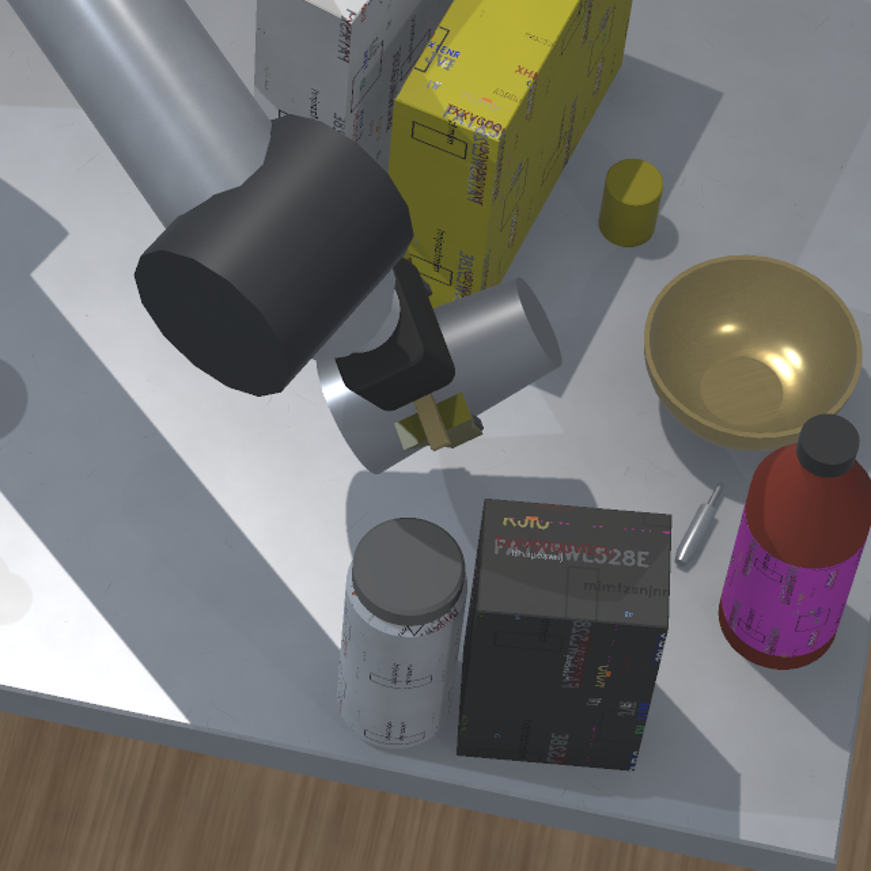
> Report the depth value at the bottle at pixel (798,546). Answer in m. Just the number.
1.85
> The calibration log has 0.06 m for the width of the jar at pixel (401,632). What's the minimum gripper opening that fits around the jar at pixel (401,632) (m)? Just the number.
0.06
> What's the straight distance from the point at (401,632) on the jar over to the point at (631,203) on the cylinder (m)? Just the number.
0.37
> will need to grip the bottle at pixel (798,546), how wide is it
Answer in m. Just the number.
0.06
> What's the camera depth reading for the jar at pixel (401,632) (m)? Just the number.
1.84
